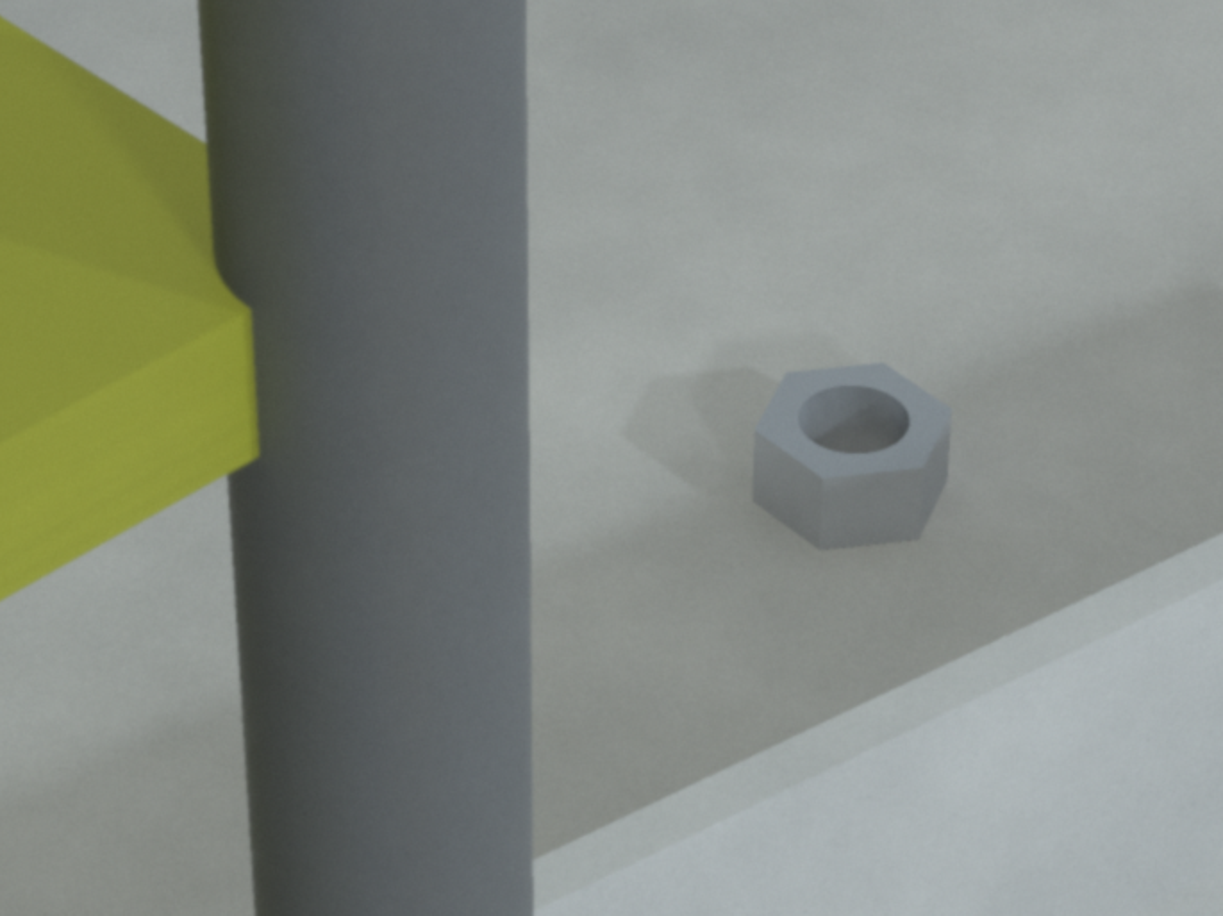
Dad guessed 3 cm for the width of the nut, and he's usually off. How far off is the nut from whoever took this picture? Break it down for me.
Real size ≈ 2.8 cm
Edge pixels: (754, 456), (948, 456)
Size in pixels = 948 − 754 = 194 px
Focal length ≈ 4190 px
Distance from the camera = focal length × real size ÷ size in pixels = 4190 × 2.8 ÷ 194 = 60.5 cm
